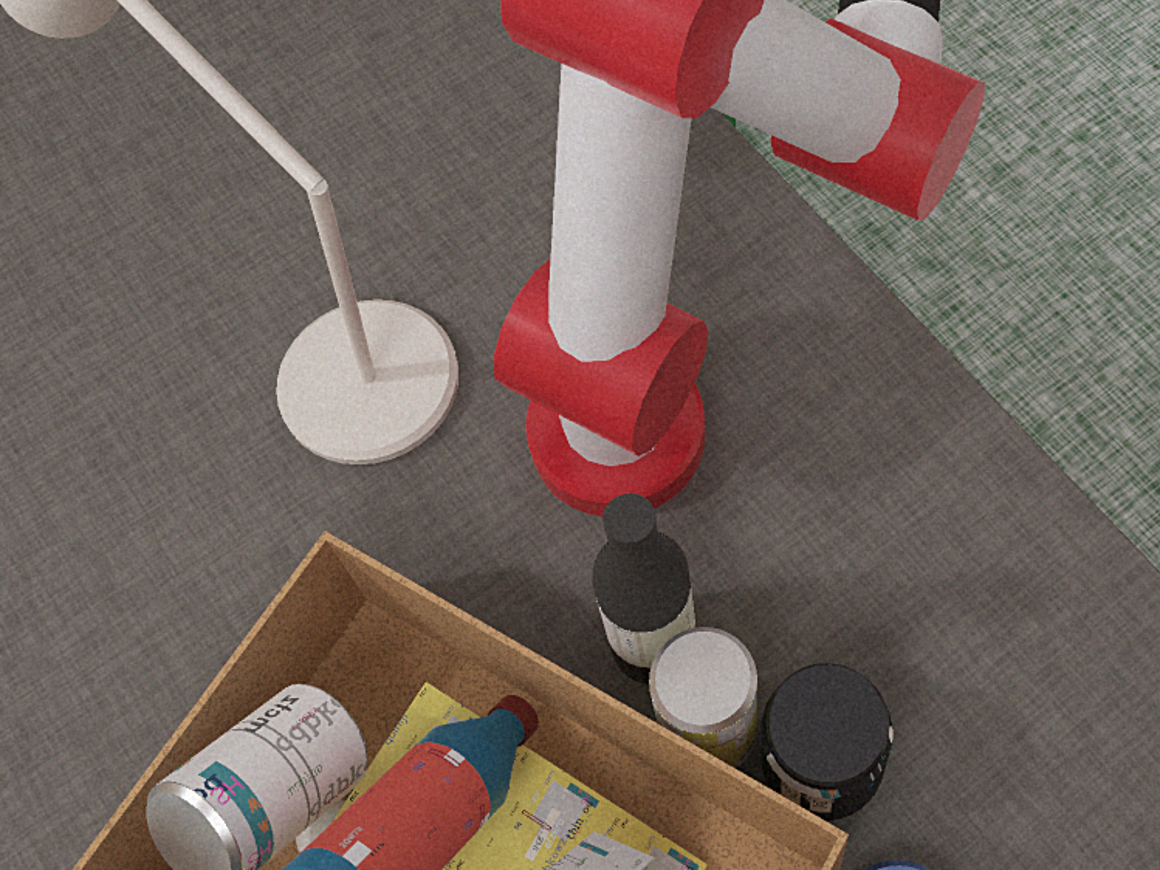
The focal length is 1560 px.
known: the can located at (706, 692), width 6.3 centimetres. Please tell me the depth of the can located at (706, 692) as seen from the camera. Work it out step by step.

Physical span = 6.3 cm (as stated)
Endpoints: (652, 697), (756, 697)
Span in the image = 756 - 652 = 104 px
Depth = focal length · physical span / span in the image = 1560 · 6.3 / 104 = 94.5 cm
